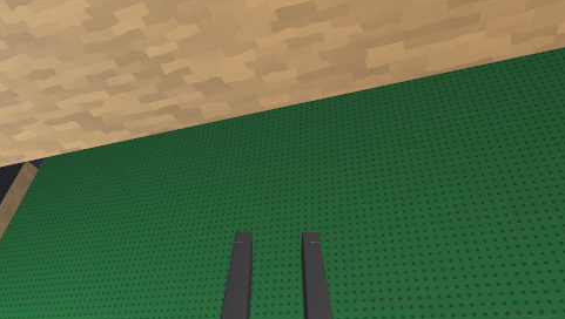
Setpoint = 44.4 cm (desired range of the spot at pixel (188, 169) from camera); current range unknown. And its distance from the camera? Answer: 91.2 cm
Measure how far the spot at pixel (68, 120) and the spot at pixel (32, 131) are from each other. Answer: 7.2 cm
